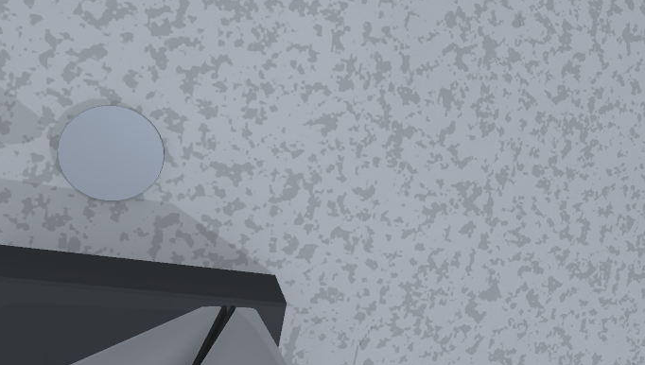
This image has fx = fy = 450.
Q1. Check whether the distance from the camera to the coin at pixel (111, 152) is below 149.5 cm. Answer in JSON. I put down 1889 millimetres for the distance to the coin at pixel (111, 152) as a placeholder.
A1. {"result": true}

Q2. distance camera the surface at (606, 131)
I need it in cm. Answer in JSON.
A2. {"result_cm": 15.8}

